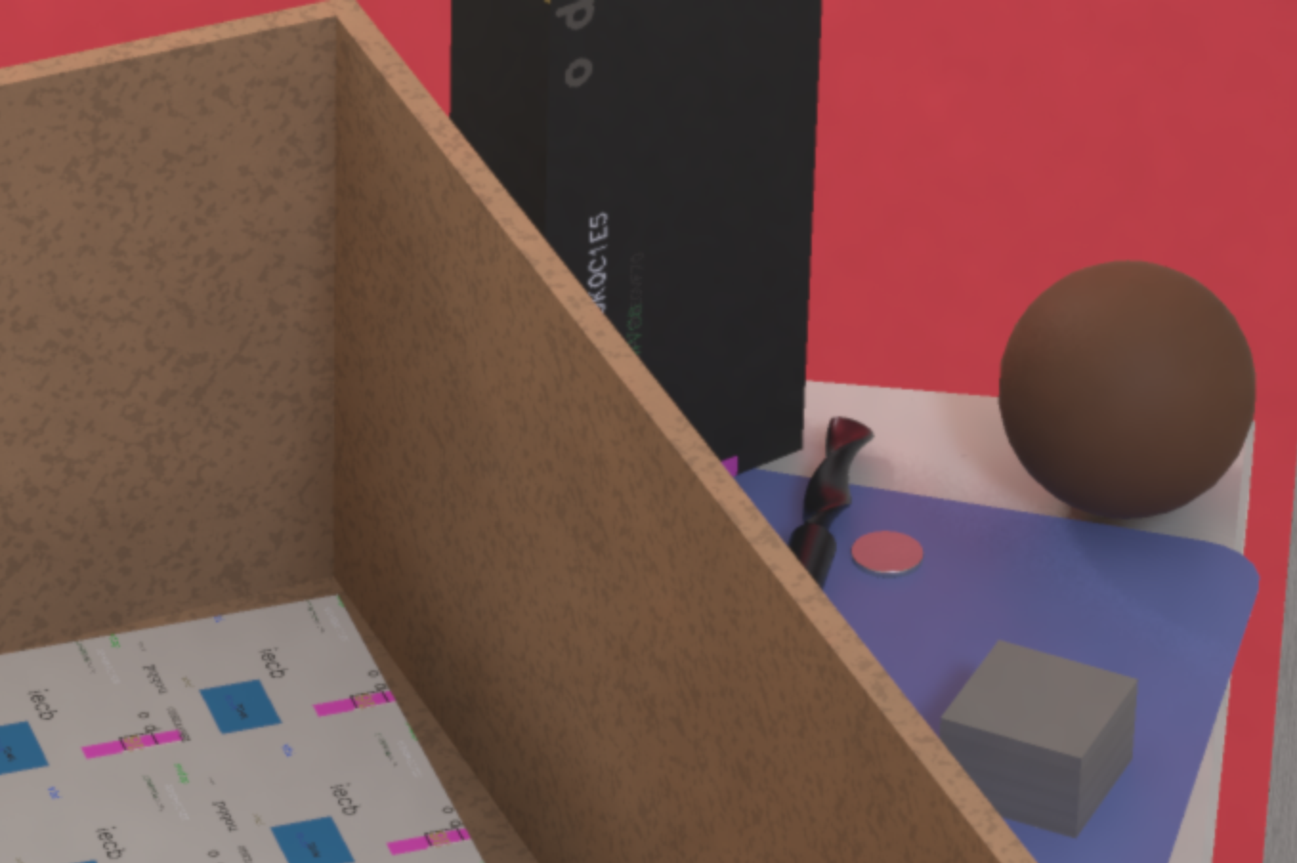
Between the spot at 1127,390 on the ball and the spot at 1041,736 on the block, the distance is 0.12 m.
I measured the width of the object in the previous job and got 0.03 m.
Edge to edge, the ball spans 0.07 m.
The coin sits 2.2 m from the camera.
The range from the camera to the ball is 2.17 m.
